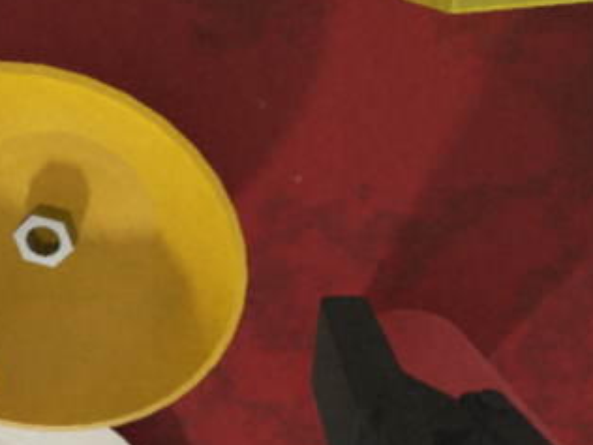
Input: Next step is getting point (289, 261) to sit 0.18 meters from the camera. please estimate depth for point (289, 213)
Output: 0.211 meters
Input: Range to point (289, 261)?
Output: 0.222 meters
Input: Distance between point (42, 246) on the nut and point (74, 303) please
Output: 0.03 meters
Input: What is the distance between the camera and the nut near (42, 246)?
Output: 0.193 meters
